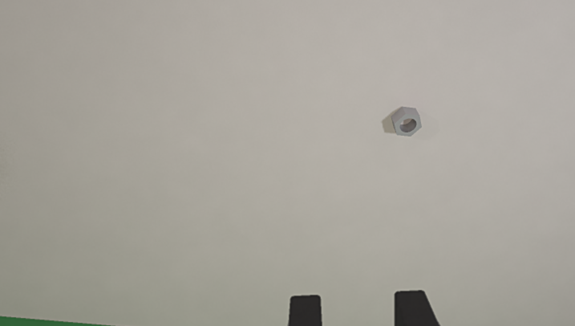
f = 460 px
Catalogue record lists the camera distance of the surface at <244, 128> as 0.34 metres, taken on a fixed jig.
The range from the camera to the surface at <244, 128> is 0.34 metres.
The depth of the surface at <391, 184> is 0.39 metres.
